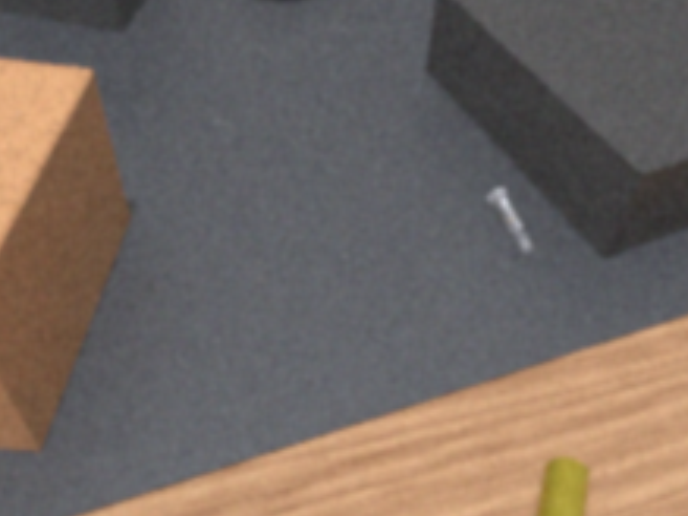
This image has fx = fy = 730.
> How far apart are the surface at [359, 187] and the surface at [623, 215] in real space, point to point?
The distance is about 8.6 centimetres.
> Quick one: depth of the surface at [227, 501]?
That's 16.9 centimetres.
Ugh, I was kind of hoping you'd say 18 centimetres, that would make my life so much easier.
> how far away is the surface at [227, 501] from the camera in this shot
It's about 16.9 centimetres away.
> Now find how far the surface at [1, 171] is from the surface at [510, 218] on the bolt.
Roughly 14.3 centimetres.
